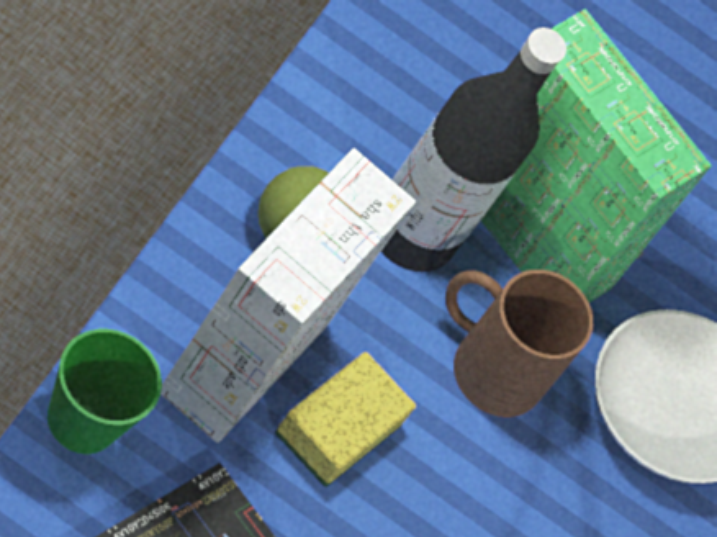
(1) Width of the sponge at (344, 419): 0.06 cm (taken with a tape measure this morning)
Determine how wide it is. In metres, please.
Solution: It looks closer to 0.06 metres, so I'd double-check that 0.06 cm.
